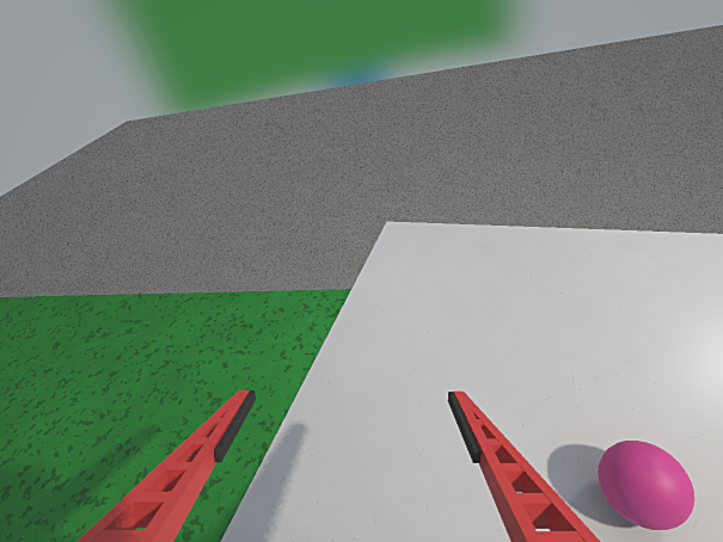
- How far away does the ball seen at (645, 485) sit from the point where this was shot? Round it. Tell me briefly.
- It's about 19 centimetres away.
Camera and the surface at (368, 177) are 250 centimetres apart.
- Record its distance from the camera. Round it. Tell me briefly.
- It's 250 centimetres away.
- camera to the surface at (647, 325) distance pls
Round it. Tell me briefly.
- That's 30 centimetres.
